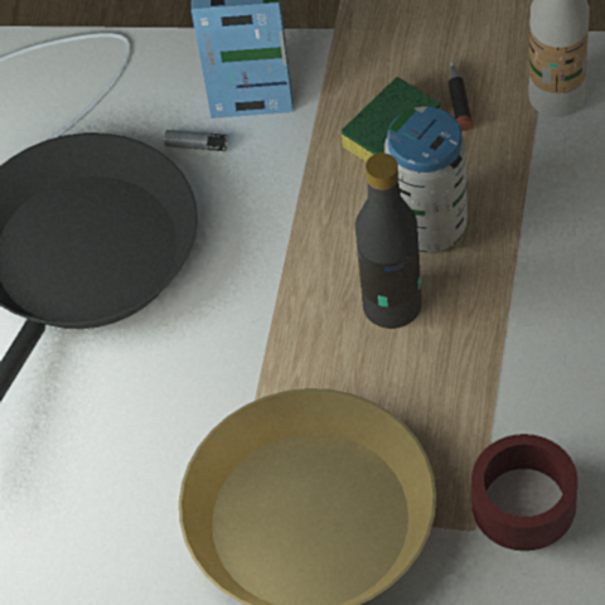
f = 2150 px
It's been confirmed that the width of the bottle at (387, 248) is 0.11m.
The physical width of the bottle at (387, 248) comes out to 0.11m.
